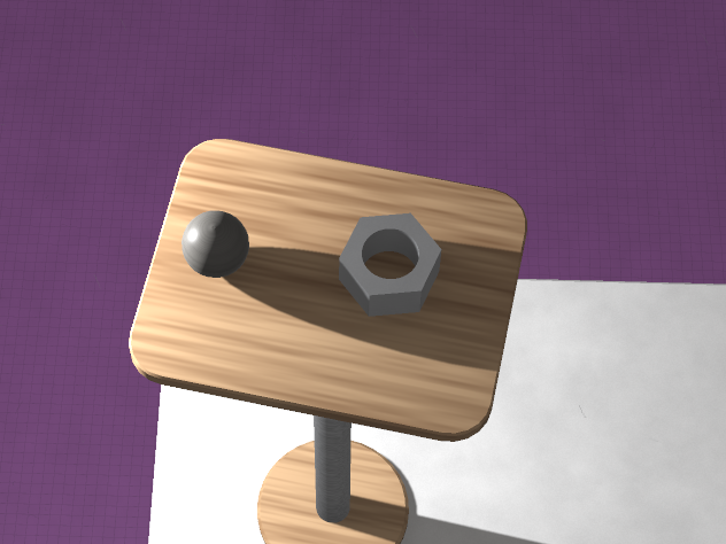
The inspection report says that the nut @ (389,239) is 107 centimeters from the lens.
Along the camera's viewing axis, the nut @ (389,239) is 107 centimeters out.
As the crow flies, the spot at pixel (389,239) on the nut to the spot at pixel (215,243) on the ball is 10 centimeters.
